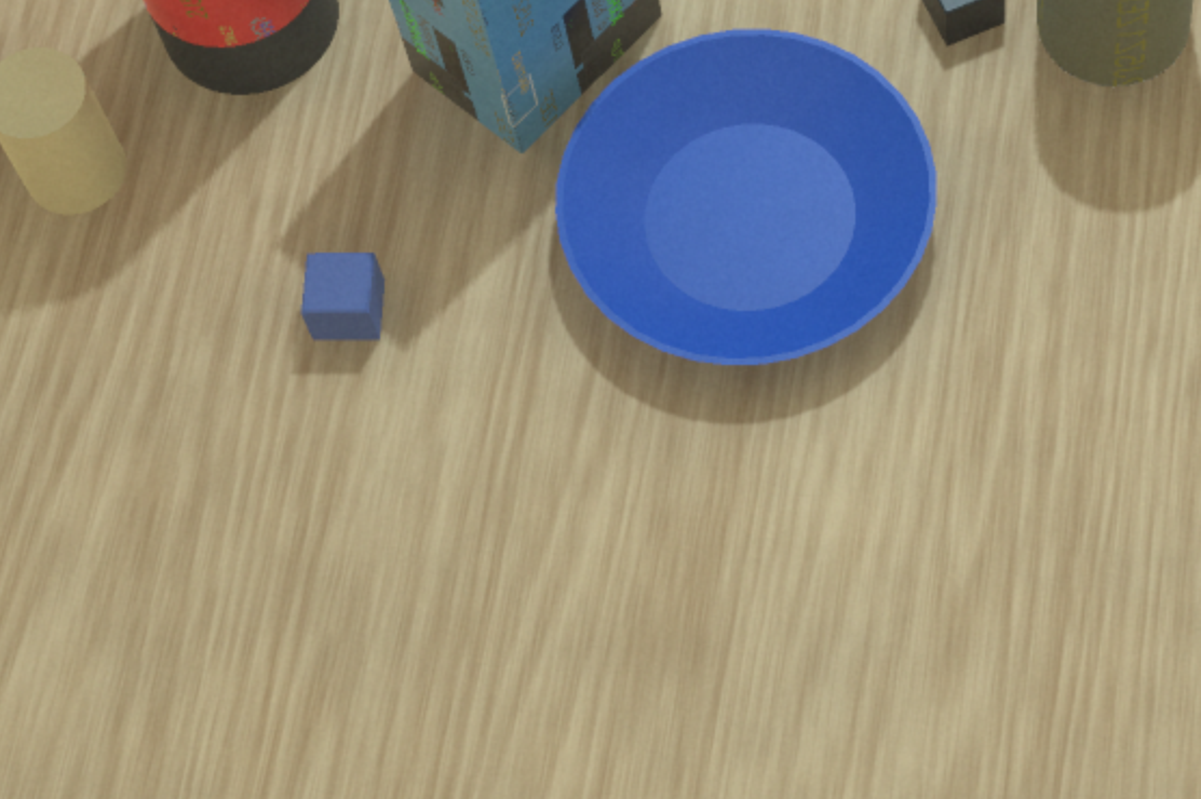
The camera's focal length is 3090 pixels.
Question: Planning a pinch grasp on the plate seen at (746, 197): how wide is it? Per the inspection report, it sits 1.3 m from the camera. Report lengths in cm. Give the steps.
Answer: Distance from the camera ≈ 130.0 cm (as stated)
Opposite edges: (556, 196), (936, 196)
Apparent size = 936 − 556 = 380 px
True size = distance from the camera × apparent size ÷ focal length = 130.0 × 380 ÷ 3090 = 16.0 cm
